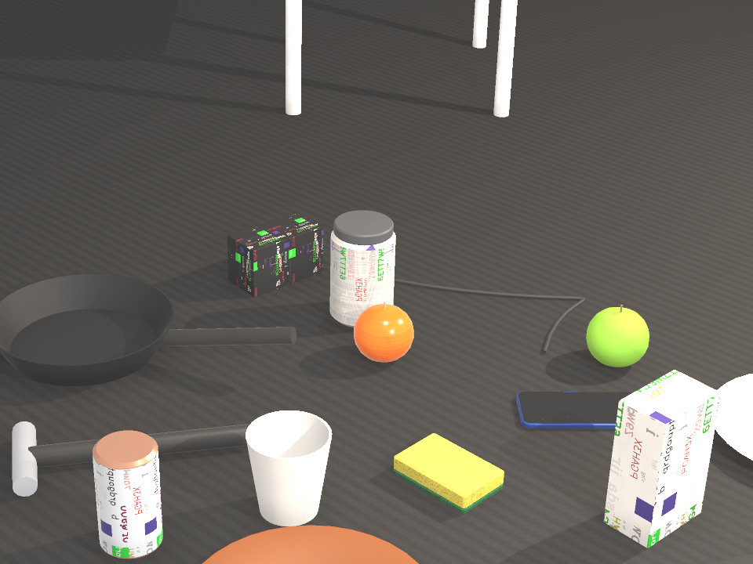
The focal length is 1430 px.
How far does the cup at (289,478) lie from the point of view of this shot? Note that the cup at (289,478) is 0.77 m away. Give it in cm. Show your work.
Depth ≈ 77.0 cm (given)
No estimate is needed, so the answer is 77.0 cm.
